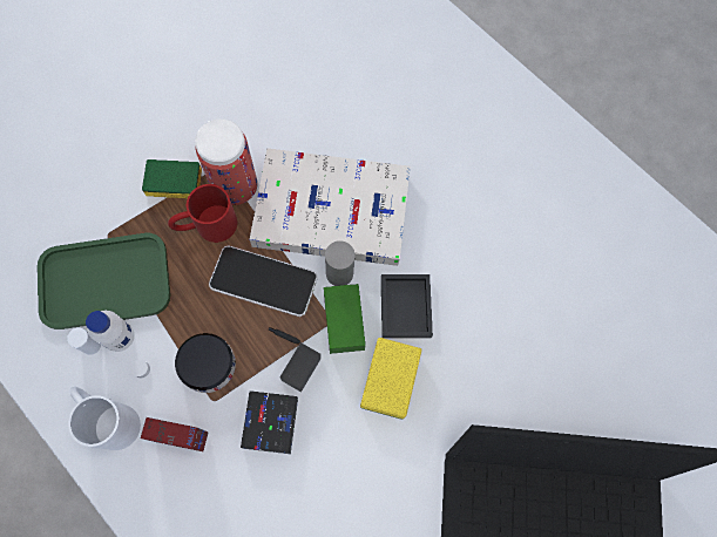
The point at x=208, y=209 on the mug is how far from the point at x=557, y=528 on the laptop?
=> Around 712 millimetres.
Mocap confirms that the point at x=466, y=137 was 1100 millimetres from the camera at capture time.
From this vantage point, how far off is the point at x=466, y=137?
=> From what you told me, 1100 millimetres.
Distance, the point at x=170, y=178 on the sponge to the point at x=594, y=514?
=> I get 800 millimetres.
